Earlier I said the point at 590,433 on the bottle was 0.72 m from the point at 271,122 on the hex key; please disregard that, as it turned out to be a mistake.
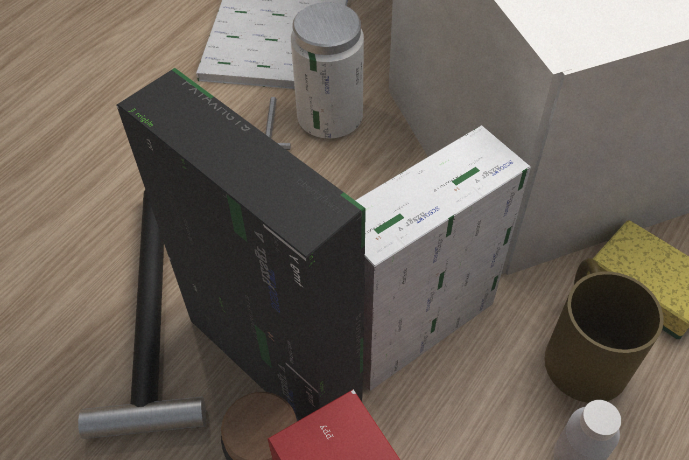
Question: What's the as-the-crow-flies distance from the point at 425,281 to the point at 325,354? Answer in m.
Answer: That's roughly 0.115 m.

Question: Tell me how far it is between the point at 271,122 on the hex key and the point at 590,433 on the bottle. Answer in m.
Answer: My estimate is 0.517 m.

